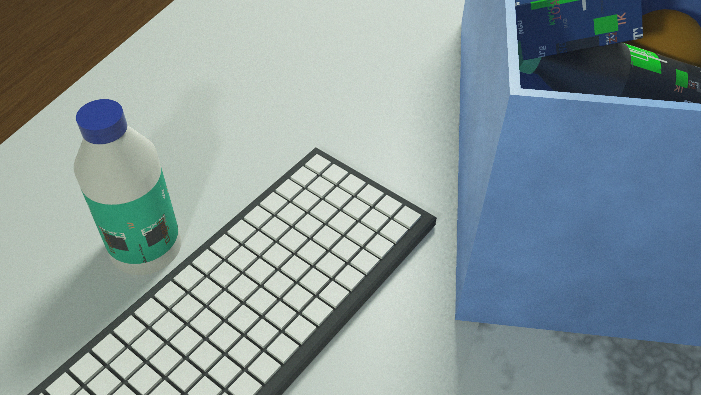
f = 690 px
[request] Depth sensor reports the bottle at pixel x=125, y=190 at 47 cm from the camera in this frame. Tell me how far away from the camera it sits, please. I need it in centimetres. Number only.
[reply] 47
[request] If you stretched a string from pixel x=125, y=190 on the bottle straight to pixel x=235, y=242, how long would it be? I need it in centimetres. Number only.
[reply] 10.4
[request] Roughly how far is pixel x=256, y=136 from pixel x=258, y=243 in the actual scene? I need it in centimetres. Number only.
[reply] 13.9
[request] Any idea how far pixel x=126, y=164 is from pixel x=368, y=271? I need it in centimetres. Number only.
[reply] 19.2
